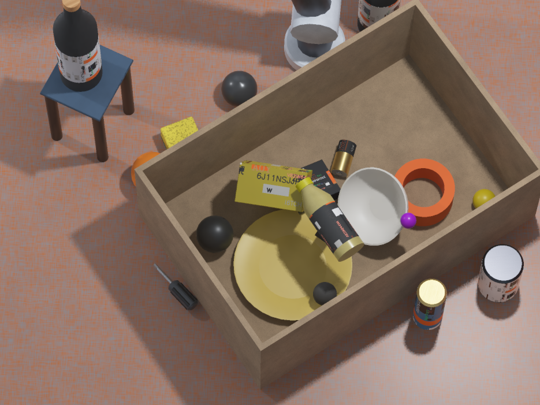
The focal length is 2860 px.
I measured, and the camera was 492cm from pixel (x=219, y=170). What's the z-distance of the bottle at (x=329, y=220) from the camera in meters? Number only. 4.72
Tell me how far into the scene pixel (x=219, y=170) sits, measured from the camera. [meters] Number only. 4.92
